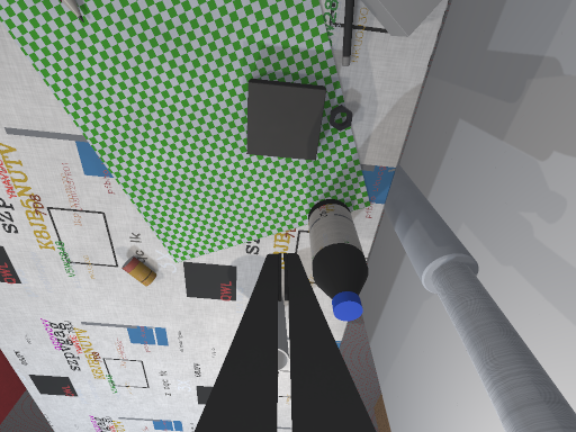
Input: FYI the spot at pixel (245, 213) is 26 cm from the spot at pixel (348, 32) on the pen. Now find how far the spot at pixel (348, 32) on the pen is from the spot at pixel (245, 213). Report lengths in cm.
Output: 26
